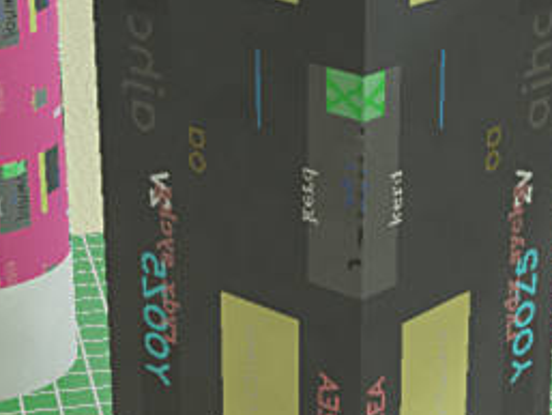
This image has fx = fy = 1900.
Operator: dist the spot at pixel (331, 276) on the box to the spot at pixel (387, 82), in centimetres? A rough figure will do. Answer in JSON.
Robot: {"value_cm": 4}
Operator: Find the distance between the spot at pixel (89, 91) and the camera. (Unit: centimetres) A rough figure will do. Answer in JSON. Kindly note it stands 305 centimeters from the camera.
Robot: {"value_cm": 305}
